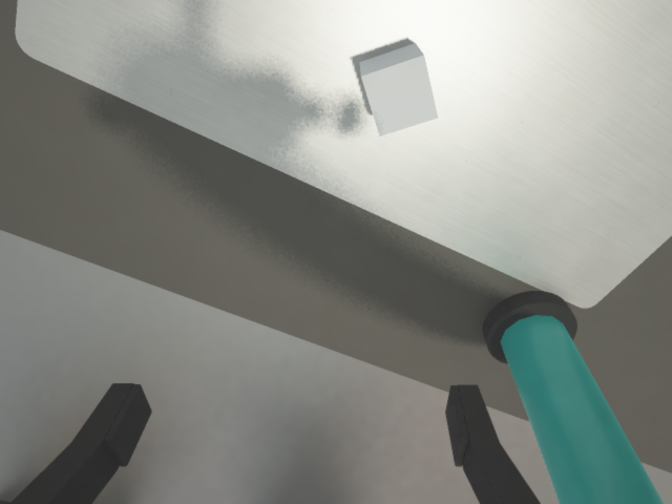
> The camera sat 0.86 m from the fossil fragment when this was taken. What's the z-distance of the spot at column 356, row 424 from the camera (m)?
1.91
